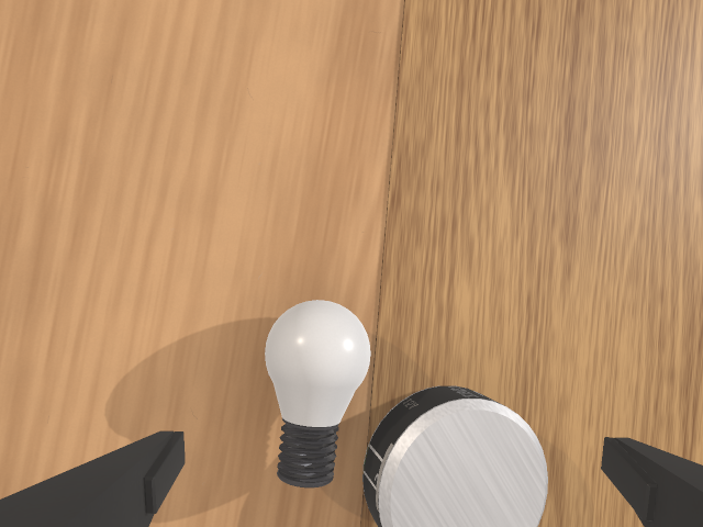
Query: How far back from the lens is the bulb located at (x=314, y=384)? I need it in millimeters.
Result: approx. 216 mm
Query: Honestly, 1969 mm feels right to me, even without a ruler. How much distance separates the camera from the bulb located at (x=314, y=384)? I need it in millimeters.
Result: approx. 216 mm
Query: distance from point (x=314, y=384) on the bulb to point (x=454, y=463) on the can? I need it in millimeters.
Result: approx. 77 mm
